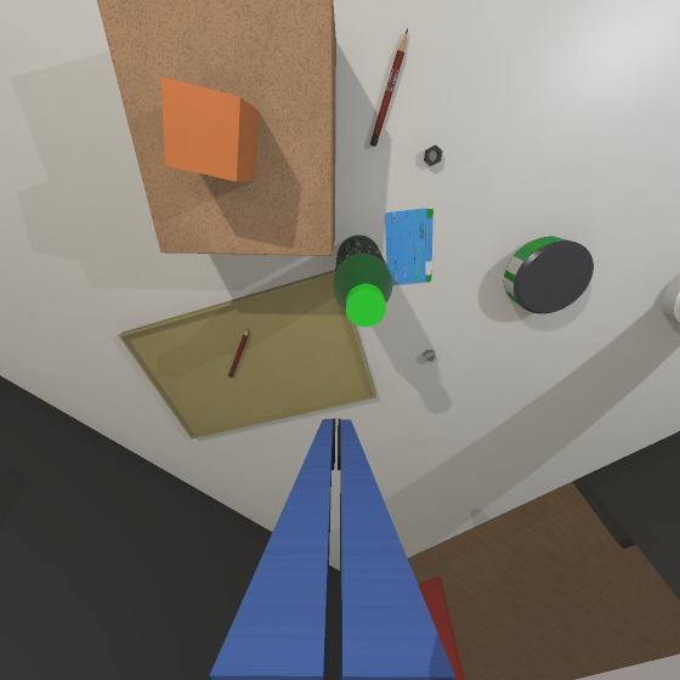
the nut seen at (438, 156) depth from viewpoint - 31.6 cm.
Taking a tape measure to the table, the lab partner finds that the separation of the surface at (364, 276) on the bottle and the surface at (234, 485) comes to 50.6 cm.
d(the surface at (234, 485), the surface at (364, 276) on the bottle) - 50.6 cm.
